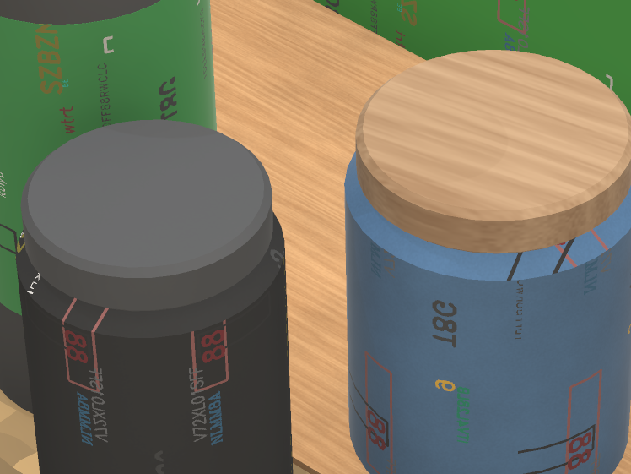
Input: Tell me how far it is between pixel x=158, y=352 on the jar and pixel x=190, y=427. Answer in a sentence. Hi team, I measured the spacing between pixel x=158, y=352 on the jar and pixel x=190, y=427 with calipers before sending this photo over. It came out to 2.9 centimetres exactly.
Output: I'll go with the given 2.9 centimetres.
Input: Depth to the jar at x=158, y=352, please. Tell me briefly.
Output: Depth: 76.6 centimetres.
